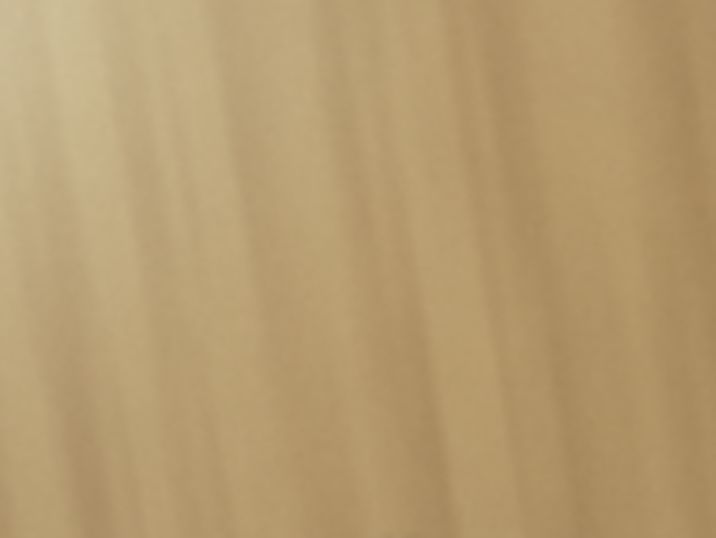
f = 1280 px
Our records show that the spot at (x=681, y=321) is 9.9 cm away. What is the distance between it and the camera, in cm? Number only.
9.9
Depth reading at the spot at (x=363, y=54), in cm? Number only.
10
